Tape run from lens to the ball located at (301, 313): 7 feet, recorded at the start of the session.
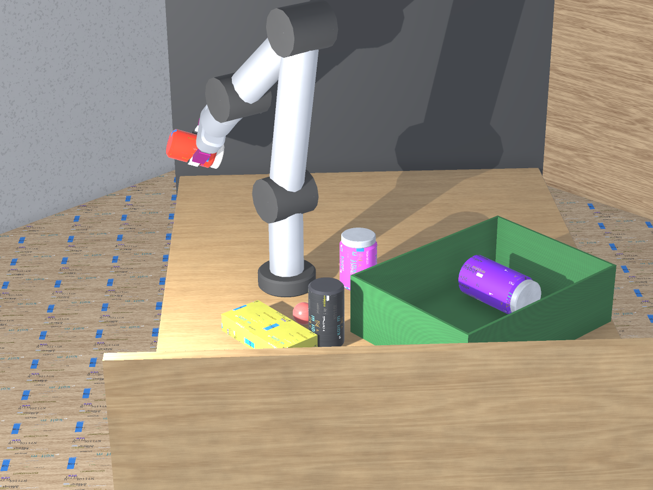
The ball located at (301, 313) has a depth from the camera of 7 feet.
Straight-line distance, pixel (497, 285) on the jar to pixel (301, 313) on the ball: 1 foot.
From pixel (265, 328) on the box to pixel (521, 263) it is 1.5 feet.
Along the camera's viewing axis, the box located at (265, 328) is 6.8 feet out.
